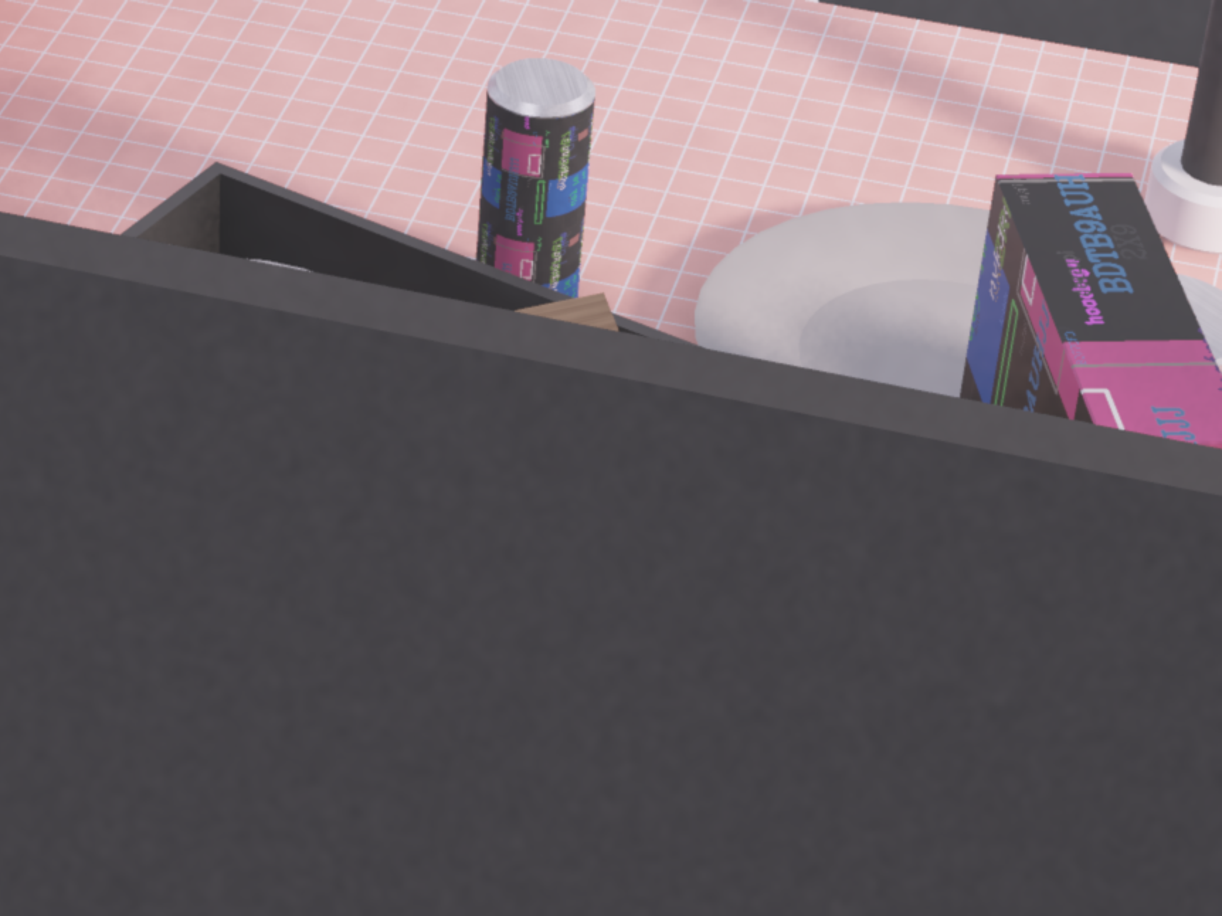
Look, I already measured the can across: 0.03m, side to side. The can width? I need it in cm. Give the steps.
Real span = 3.0 cm (from the question)
No estimate is needed, so the answer is 3.0 cm.
